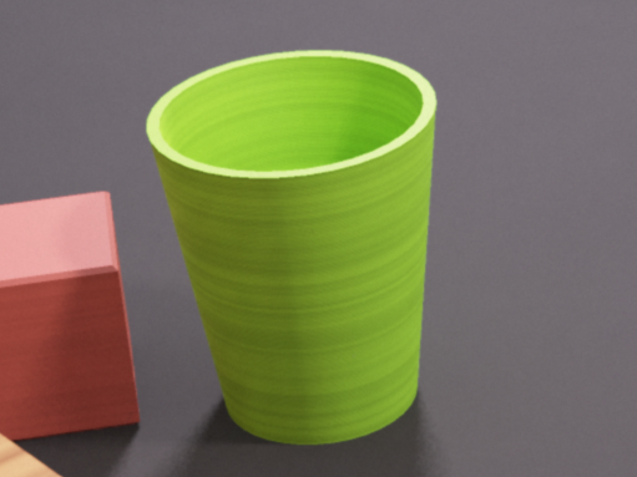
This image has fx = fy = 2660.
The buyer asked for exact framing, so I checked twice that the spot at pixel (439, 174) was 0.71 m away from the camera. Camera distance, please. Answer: 0.71 m.
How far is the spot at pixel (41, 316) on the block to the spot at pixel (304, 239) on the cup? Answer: About 0.069 m.
